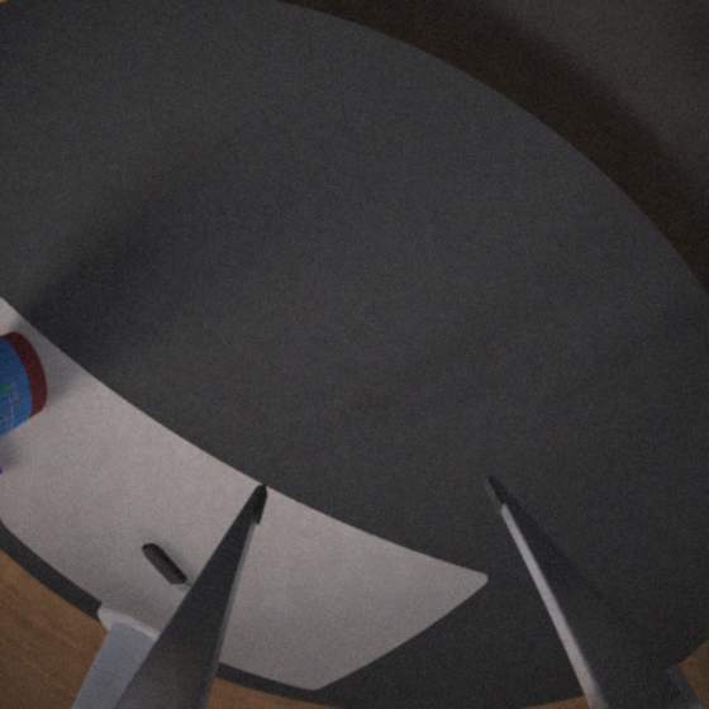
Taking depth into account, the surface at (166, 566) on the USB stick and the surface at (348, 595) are 12.9 cm apart.
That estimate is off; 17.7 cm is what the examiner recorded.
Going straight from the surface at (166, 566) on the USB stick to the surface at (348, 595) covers 17.7 cm.
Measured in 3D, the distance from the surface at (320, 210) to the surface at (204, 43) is 14.9 cm.
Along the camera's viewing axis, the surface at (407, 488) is 24.1 cm out.
